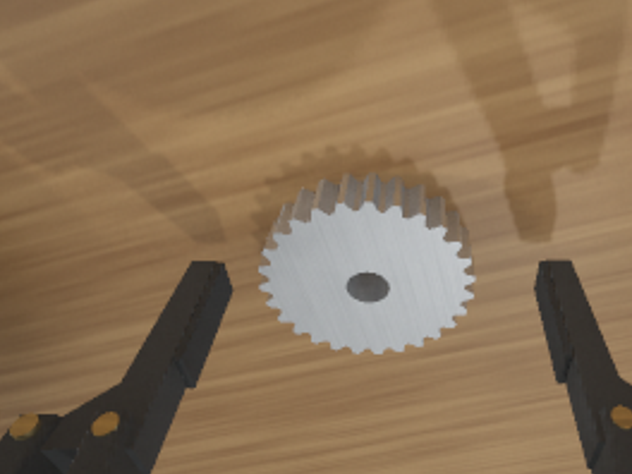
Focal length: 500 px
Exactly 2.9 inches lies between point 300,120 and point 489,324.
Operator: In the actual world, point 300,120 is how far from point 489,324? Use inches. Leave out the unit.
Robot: 2.9
